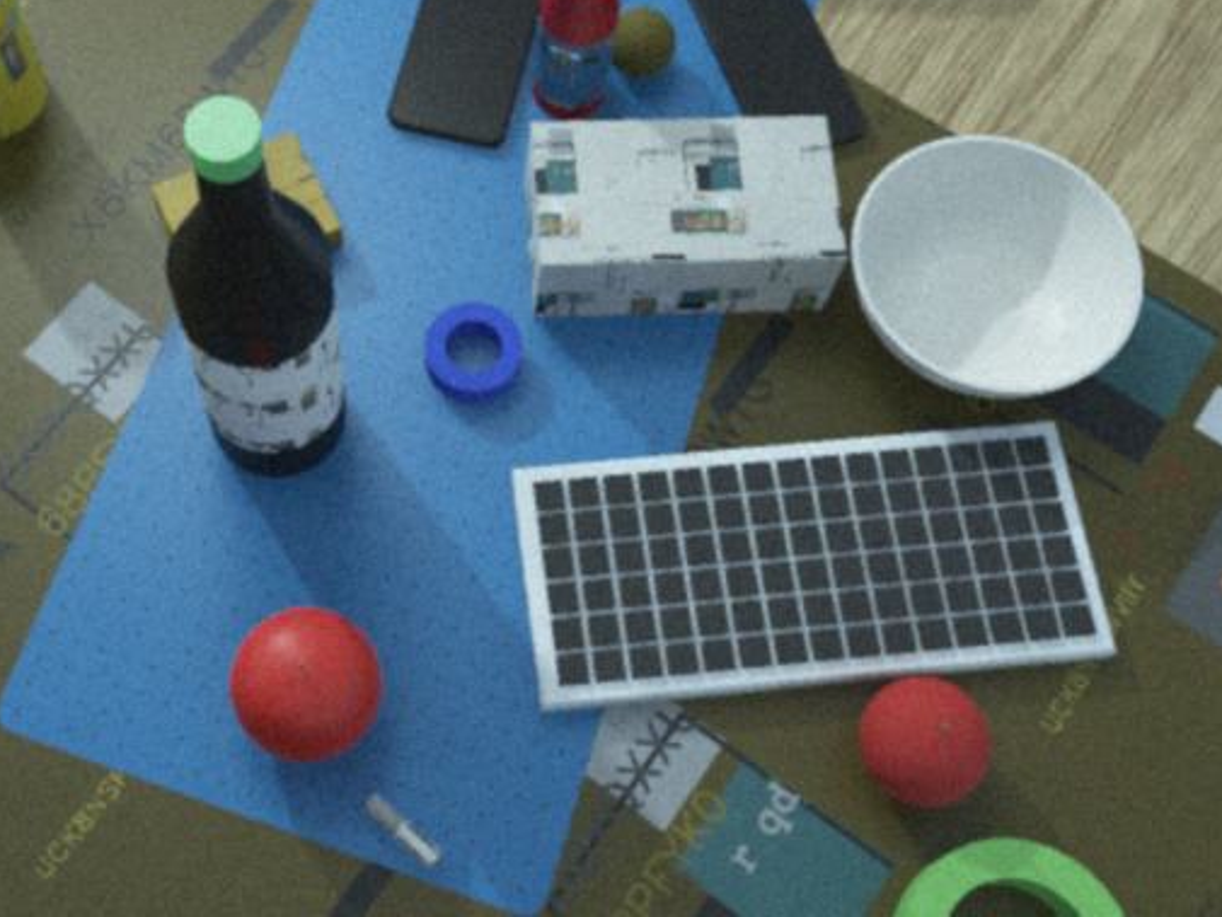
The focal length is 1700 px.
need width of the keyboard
About 12.8 centimeters
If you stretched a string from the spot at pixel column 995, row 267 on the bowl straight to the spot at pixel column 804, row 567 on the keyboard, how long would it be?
About 22.7 centimeters
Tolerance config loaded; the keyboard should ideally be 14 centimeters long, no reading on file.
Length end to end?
About 29.8 centimeters
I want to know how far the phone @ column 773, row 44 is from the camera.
About 104.5 centimeters
